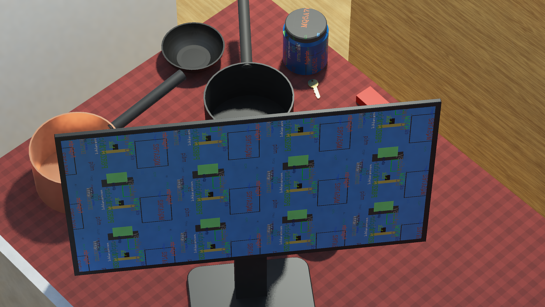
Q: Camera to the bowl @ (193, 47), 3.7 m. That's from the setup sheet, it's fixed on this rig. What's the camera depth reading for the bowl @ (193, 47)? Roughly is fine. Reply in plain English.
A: Measured from the camera, the bowl @ (193, 47) is 3.7 m away.
